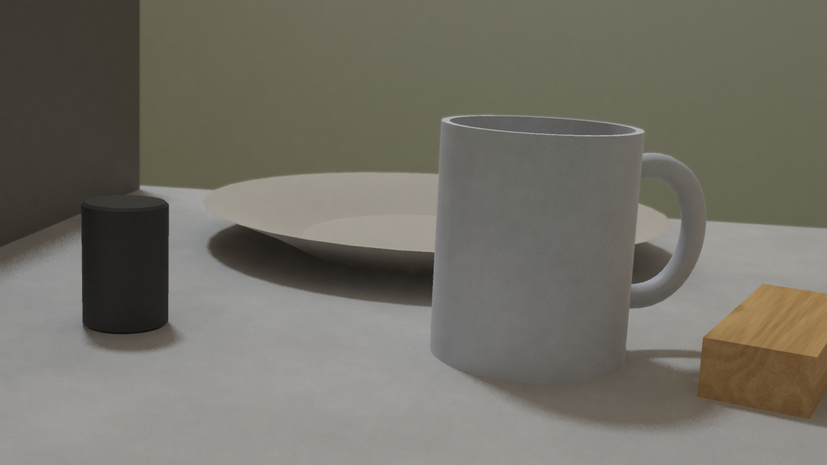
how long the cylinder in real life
~55 mm
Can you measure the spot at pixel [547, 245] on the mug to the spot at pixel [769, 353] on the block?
~84 mm
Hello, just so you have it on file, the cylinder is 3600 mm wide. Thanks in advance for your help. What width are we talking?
3600 mm can't be right. It looks like about 33 mm.
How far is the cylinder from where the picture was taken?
~425 mm
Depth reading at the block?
~376 mm
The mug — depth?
~387 mm
